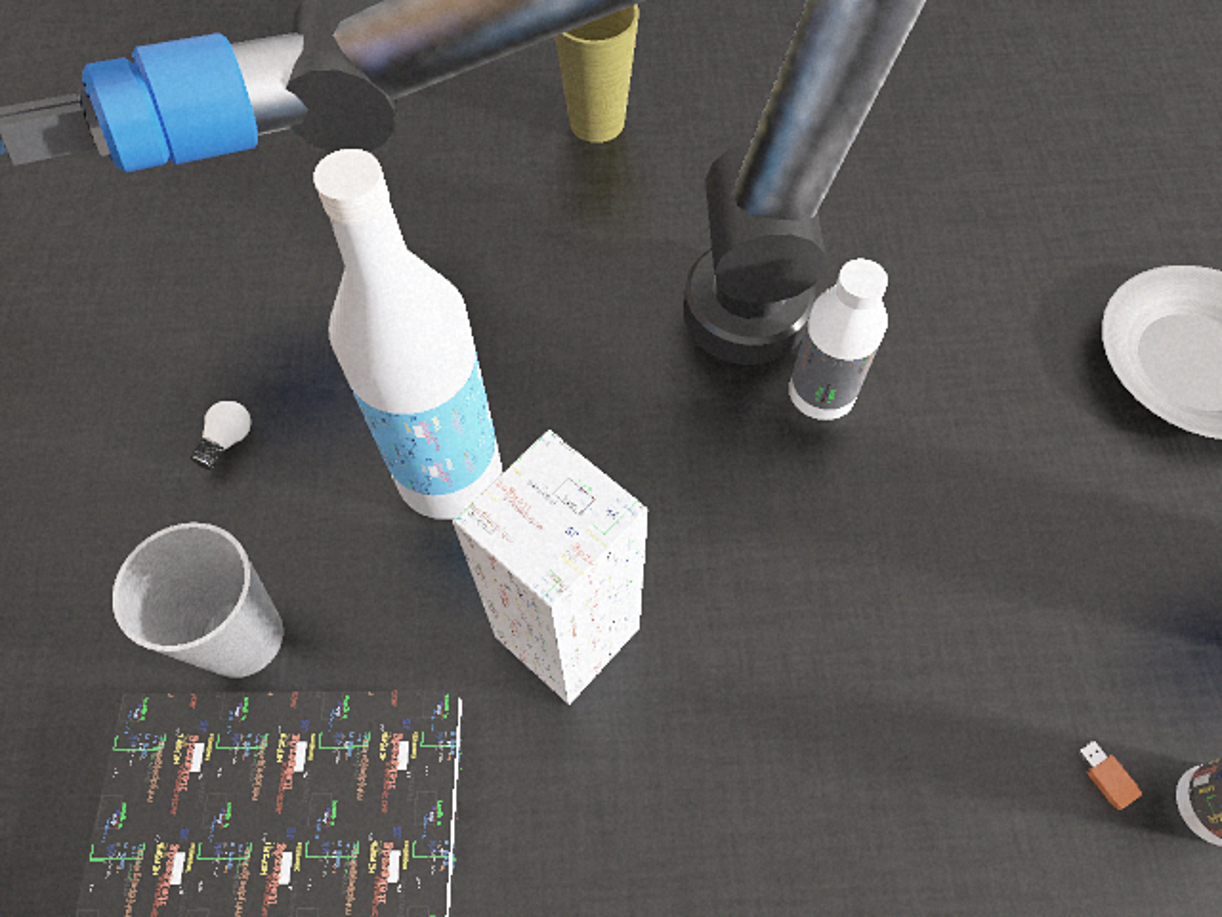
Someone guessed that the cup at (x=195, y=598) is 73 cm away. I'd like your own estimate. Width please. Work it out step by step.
Distance ≈ 59.8 cm
Endpoints: (123, 565), (280, 623)
Span in the image = sqrt((280 - 123)^2 + (623 - 565)^2) = 167 px
Focal length ≈ 980 px
True span = distance * span in the image / focal length = 59.8 * 167 / 980 = 10.2 cm
